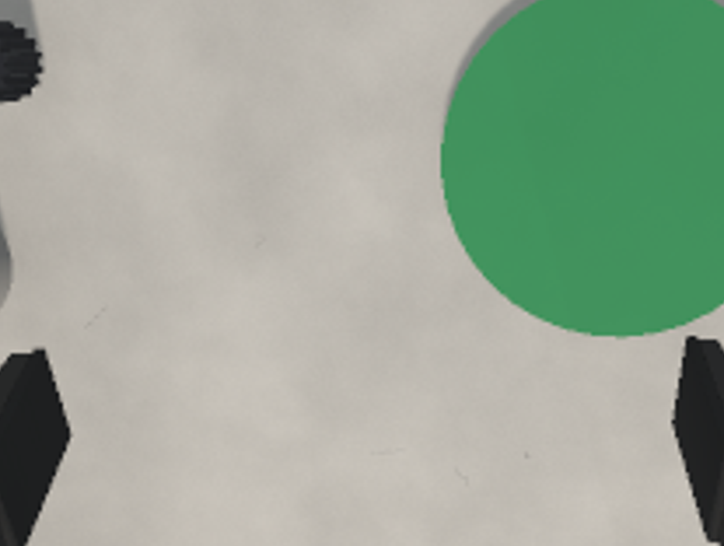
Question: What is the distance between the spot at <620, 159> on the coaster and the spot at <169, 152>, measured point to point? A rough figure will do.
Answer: Around 14 centimeters.

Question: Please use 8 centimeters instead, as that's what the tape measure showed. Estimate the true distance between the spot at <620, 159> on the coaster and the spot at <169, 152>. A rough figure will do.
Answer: 8 centimeters

